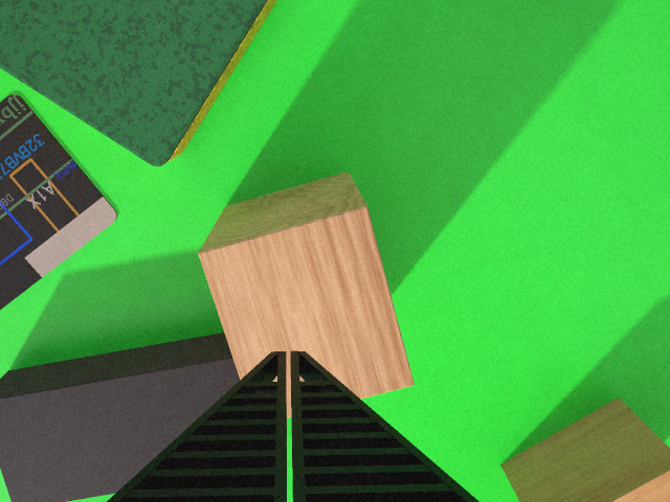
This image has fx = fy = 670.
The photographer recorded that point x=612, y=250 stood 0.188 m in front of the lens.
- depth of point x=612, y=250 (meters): 0.188
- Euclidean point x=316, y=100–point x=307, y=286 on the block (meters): 0.062
